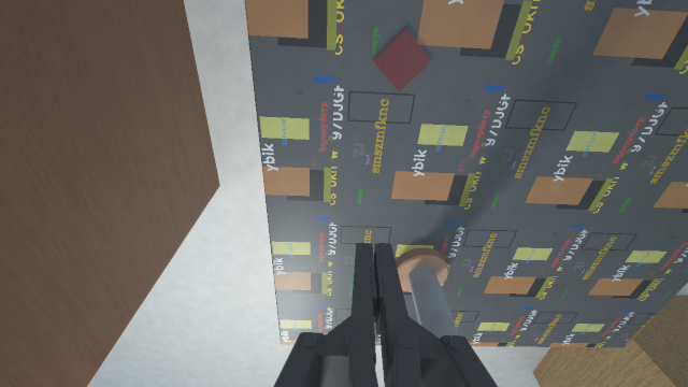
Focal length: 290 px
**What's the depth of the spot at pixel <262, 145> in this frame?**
~37.7 centimeters

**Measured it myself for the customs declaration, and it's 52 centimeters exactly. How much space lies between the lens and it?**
52 centimeters

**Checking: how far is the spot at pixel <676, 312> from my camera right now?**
~203.7 centimeters

